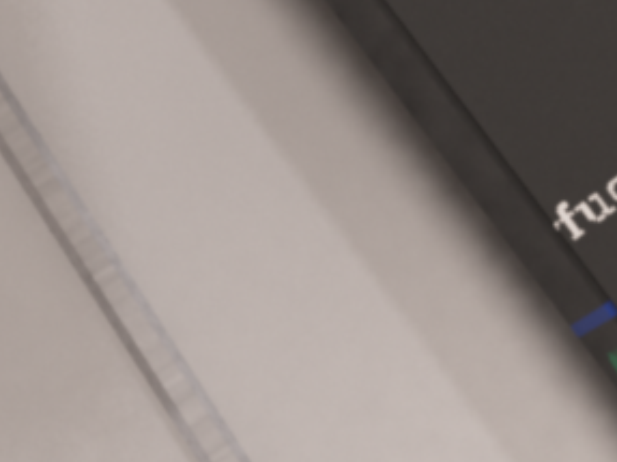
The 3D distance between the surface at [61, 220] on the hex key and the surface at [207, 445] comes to 3 centimetres.
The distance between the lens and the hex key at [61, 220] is 38 centimetres.
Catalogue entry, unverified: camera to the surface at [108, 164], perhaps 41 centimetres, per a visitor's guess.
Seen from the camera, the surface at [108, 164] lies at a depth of 39 centimetres.
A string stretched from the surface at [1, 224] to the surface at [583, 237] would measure 8 centimetres.
